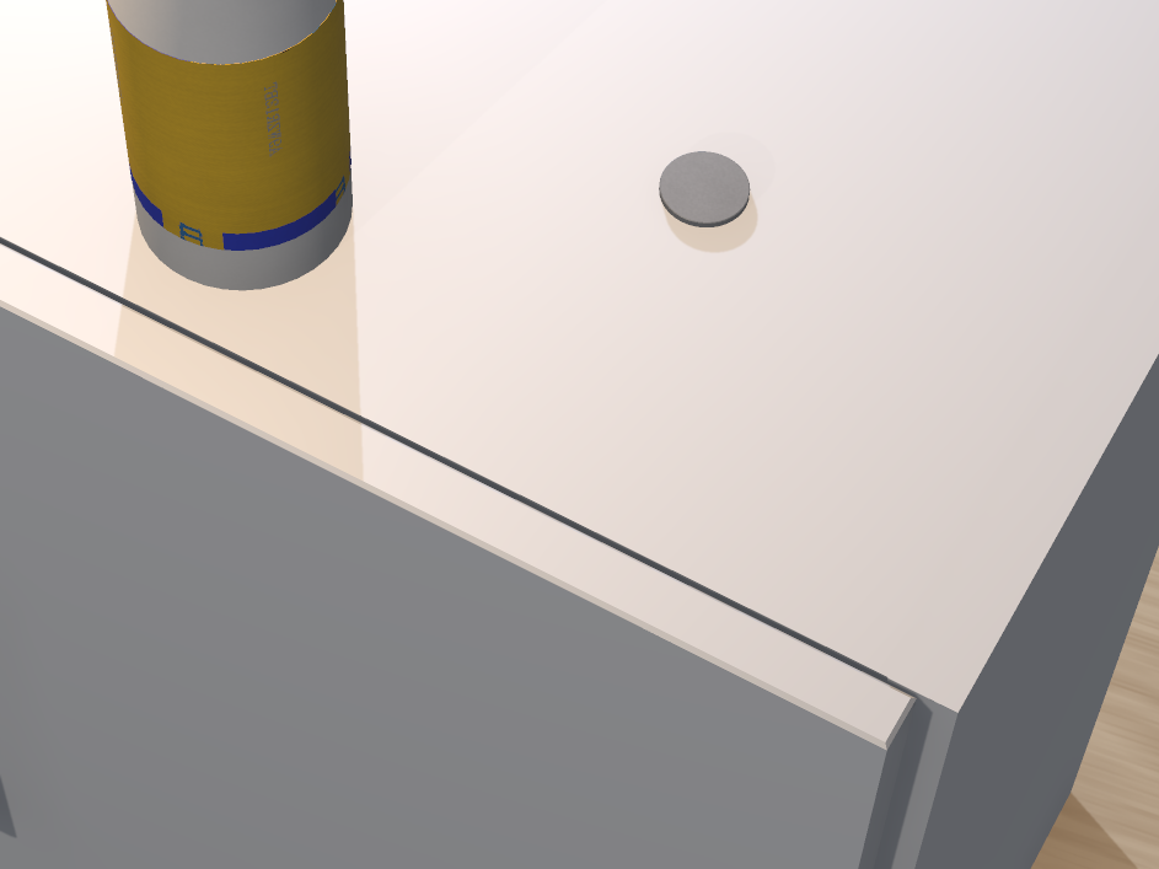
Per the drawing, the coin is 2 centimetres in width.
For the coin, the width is 2 centimetres.
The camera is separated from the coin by 70 centimetres.
